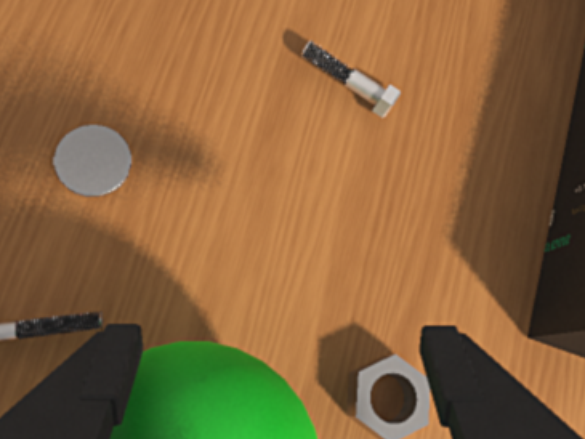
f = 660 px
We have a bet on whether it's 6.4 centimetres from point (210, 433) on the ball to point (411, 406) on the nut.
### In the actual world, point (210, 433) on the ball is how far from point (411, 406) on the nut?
7.3 centimetres

